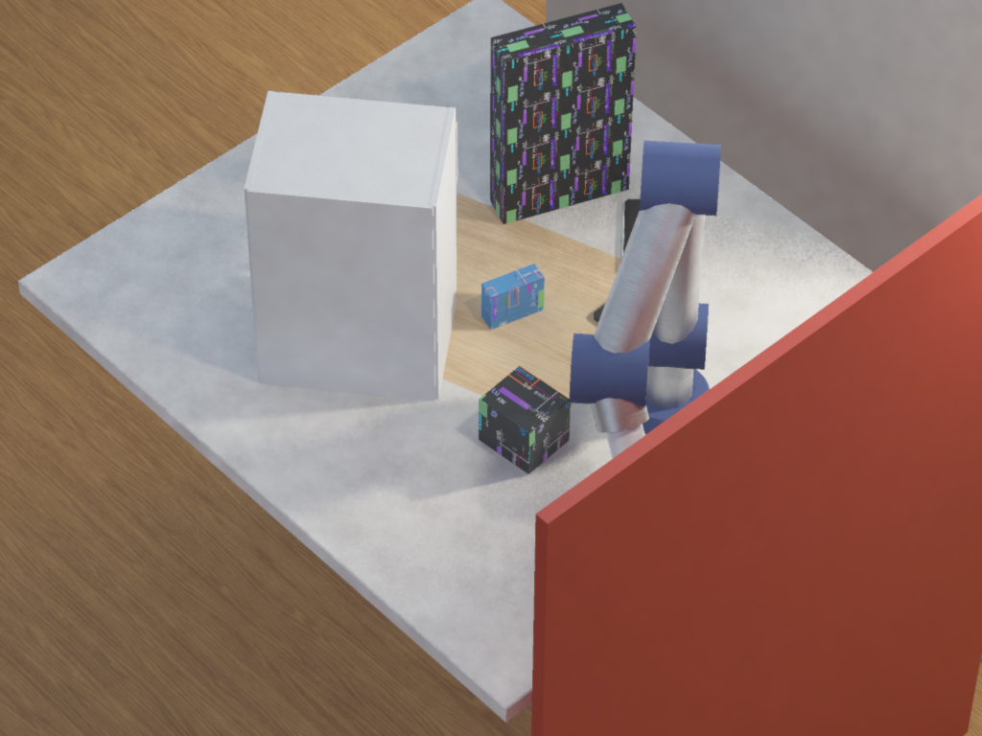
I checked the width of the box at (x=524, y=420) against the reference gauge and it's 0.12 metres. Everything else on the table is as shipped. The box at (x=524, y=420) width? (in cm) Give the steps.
Physical size ≈ 12.0 cm, as given
There's nothing to calculate: the width is 12.0 cm.
